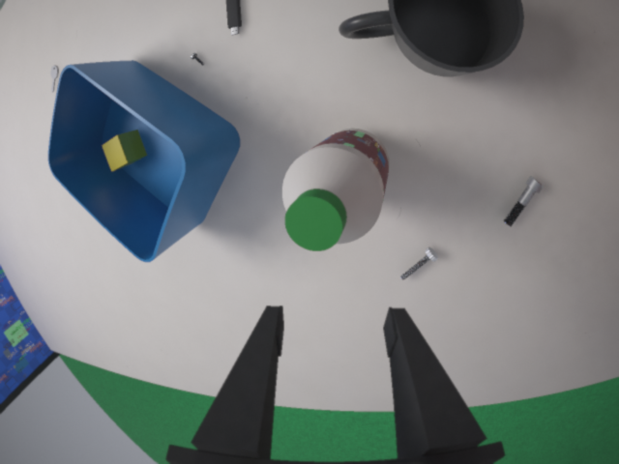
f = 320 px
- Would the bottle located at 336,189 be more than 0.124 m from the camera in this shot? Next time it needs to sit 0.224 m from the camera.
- yes
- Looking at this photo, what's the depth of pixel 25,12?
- 0.287 m
